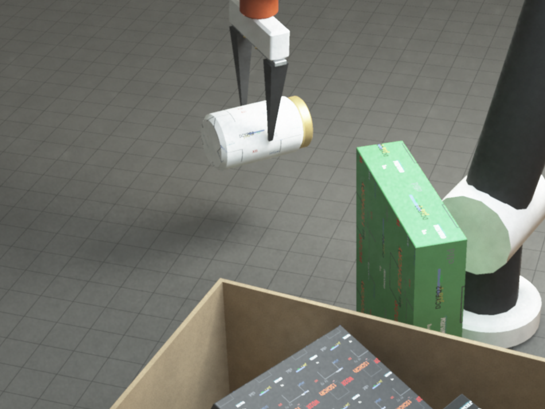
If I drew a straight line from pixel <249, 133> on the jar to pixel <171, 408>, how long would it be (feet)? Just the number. 1.6
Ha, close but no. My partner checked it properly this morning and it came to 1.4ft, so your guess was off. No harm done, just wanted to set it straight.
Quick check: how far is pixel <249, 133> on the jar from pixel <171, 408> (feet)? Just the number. 1.4
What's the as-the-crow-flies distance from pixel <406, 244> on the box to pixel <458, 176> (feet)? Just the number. 1.9
